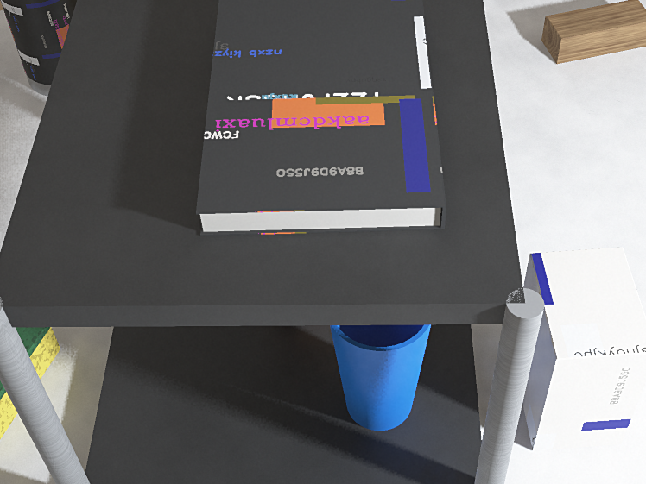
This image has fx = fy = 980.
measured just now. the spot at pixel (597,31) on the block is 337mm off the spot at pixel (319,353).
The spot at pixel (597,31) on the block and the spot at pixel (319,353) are 337mm apart.
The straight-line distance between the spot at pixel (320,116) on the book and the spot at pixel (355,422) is 184mm.
